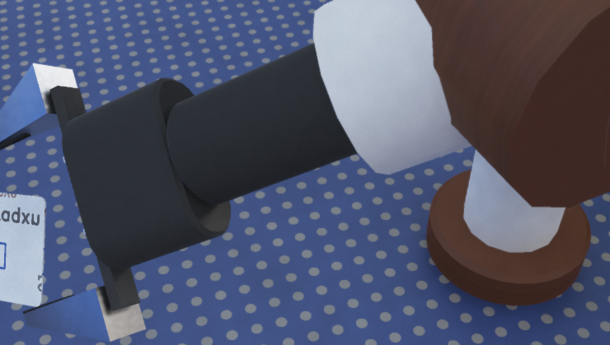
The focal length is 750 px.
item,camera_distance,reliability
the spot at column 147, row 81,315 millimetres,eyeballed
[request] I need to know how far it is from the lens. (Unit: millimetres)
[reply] 771 millimetres.
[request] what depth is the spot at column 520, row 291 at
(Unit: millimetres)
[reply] 551 millimetres.
